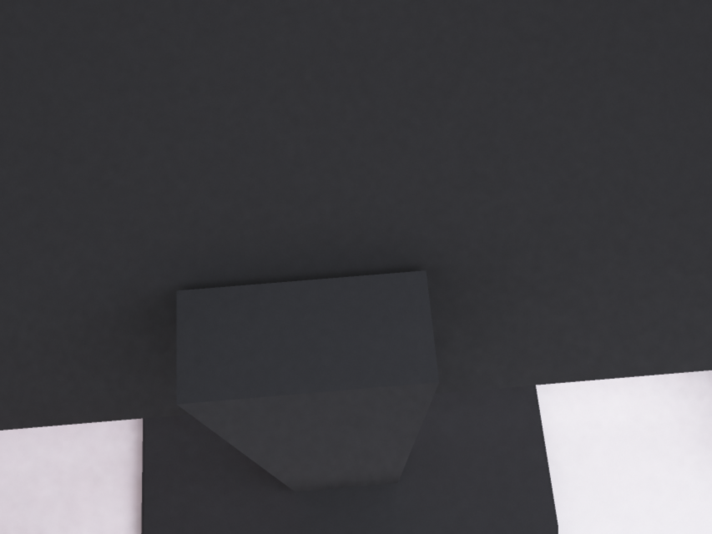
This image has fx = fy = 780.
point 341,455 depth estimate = 273 mm
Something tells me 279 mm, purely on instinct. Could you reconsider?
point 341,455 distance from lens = 273 mm
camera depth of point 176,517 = 413 mm
